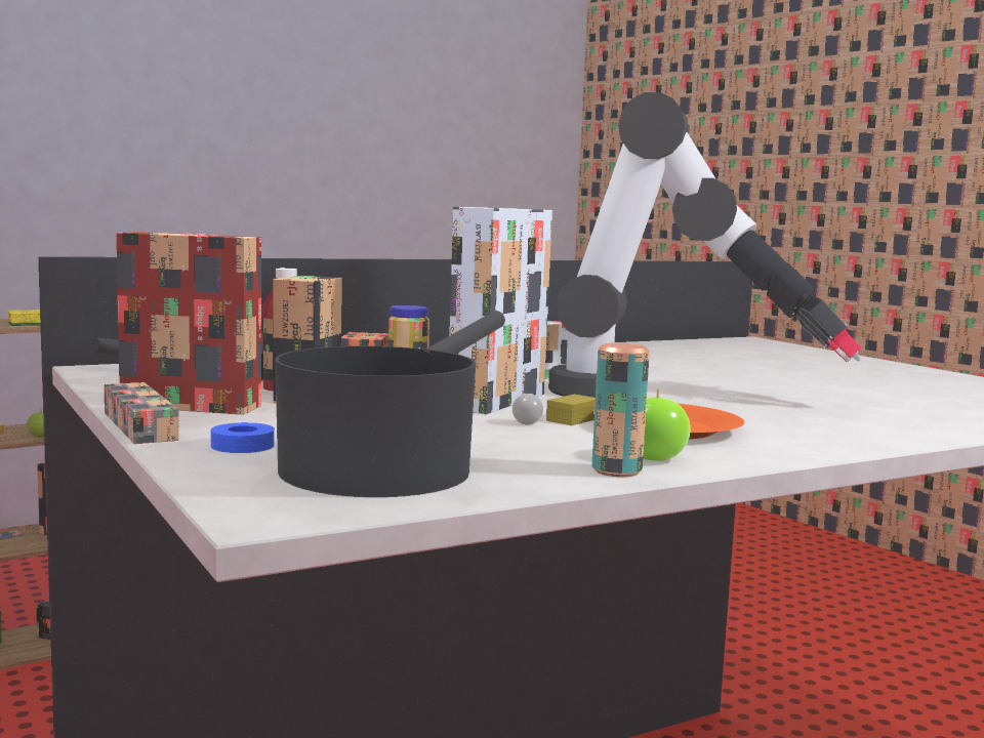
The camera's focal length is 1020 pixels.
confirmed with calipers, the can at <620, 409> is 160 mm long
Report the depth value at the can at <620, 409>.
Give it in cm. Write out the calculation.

Actual span = 16.0 cm (given)
Opposite edges: (616, 476), (624, 343)
Apparent span = √((624 - 616)² + (476 - 343)²) = 133 px
Depth = focal length · actual span / apparent span = 1020 · 16.0 / 133 = 122.7 cm
